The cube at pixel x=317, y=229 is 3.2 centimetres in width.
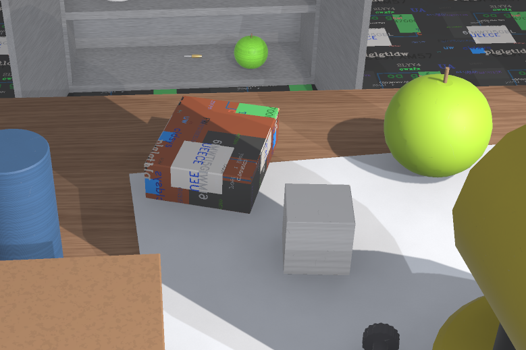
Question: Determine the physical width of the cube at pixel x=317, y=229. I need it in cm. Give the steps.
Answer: Physical size = 3.2 cm (given)
So the width is 3.2 cm.
